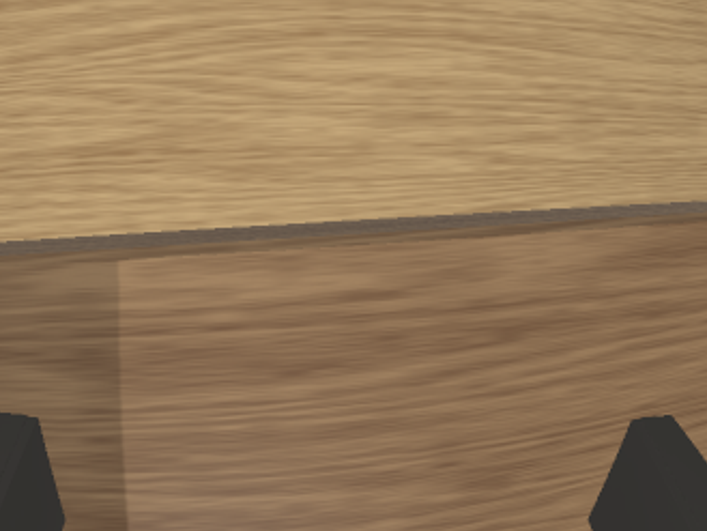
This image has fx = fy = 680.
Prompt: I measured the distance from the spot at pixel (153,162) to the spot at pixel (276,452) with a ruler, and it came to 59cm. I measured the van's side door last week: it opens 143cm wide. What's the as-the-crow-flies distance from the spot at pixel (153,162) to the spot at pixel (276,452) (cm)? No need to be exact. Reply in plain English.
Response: From the spot at pixel (153,162) to the spot at pixel (276,452) it is 59cm.

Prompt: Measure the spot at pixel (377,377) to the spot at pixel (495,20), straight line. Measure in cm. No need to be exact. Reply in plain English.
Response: The straight-line distance between the spot at pixel (377,377) and the spot at pixel (495,20) is 68cm.

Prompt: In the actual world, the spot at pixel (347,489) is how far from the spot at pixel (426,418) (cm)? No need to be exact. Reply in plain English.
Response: The Euclidean distance from the spot at pixel (347,489) to the spot at pixel (426,418) measures 2cm.

